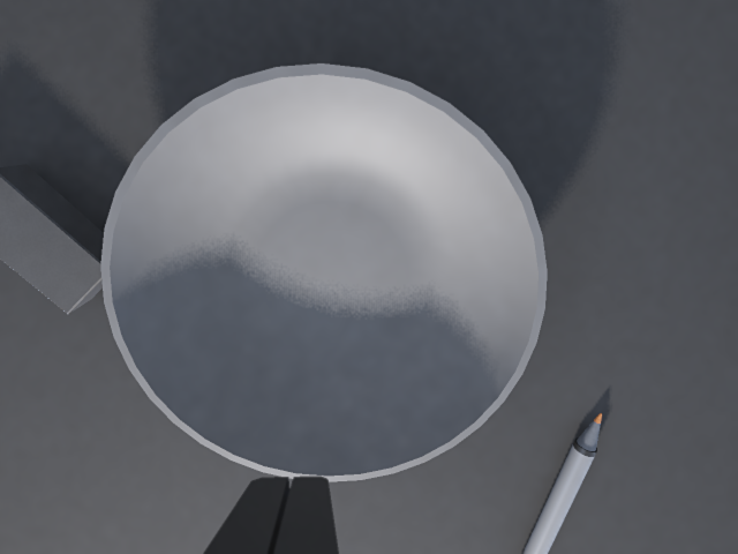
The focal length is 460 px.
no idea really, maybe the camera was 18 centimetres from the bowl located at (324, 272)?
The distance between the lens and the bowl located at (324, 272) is 18.8 centimetres.
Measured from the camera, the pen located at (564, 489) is 21.9 centimetres away.
